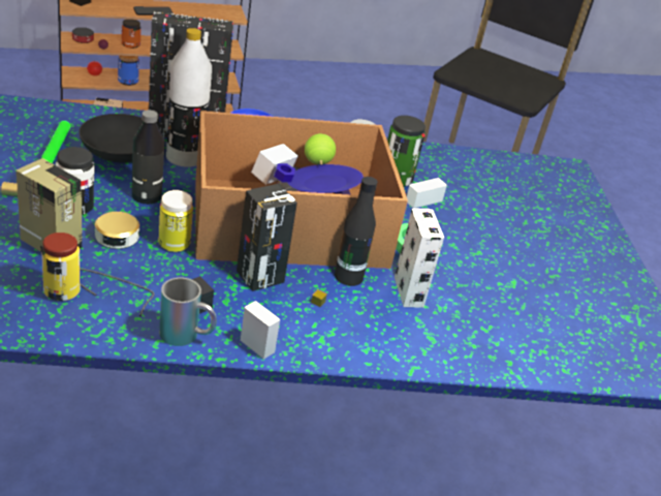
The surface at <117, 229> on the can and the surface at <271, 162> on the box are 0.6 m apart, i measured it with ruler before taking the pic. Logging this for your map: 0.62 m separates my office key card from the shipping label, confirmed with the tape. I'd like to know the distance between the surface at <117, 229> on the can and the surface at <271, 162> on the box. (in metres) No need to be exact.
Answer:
0.6 m
